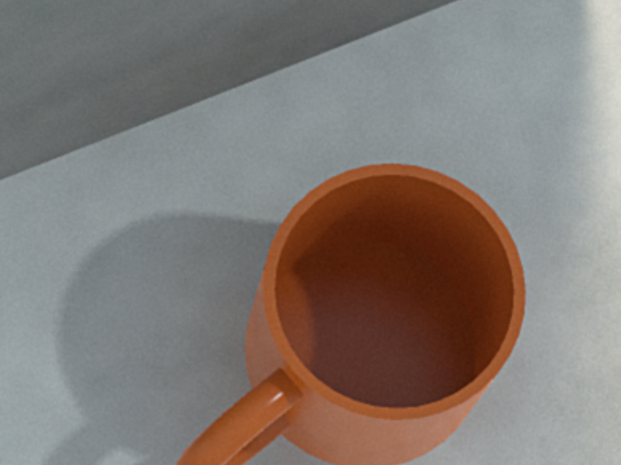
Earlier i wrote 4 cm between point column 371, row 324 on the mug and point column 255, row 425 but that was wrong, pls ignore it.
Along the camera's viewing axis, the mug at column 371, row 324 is 89.5 cm out.
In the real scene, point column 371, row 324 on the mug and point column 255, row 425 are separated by 8.5 cm, point to point.
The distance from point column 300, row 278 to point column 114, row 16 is 13.3 cm.
